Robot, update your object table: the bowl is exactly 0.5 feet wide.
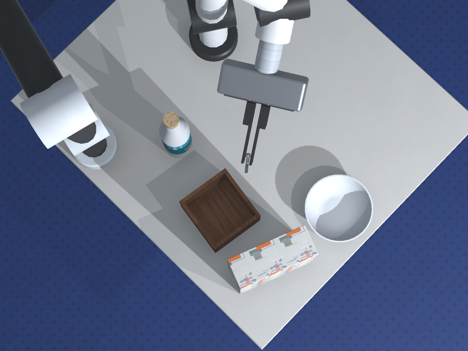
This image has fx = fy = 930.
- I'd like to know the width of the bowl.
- 0.5 feet
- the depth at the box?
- 6.2 feet
